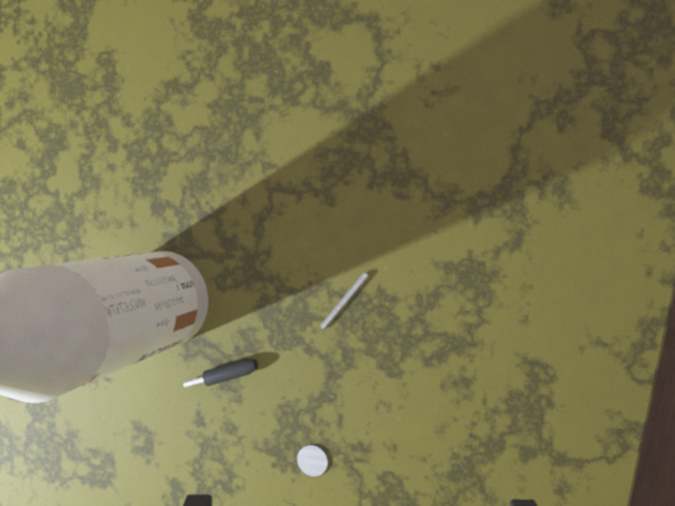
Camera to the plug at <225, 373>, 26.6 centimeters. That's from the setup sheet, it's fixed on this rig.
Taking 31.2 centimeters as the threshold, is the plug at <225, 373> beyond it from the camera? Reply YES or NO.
NO
